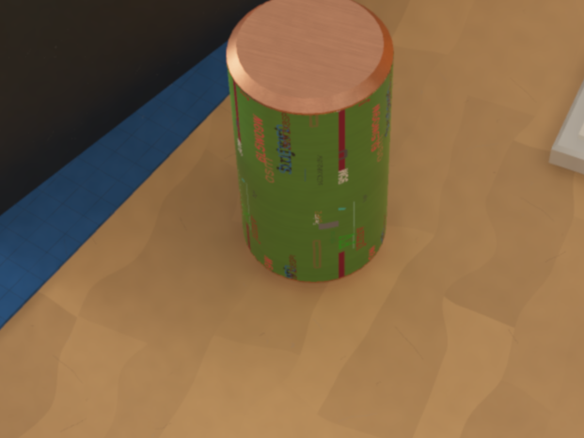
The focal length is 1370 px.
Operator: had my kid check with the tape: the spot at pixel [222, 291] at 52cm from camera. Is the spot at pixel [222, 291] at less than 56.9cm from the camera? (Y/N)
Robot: Y
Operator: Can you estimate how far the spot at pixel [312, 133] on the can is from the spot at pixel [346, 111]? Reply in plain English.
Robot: The straight-line distance between the spot at pixel [312, 133] on the can and the spot at pixel [346, 111] is 1.4cm.
